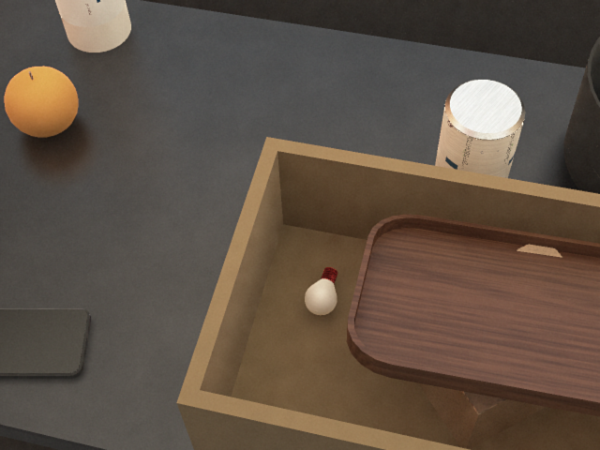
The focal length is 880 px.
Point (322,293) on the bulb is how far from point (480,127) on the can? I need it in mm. 209
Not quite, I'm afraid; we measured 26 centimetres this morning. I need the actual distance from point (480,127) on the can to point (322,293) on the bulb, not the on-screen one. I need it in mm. 260
